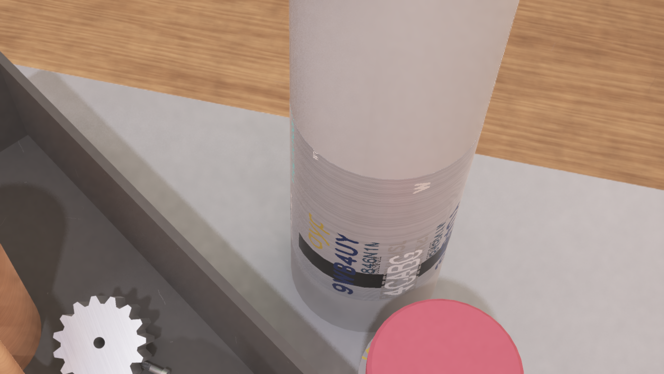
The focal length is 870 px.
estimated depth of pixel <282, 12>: 1.81 m
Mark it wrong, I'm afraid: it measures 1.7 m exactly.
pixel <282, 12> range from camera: 1.7 m
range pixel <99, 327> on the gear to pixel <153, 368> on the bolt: 0.04 m
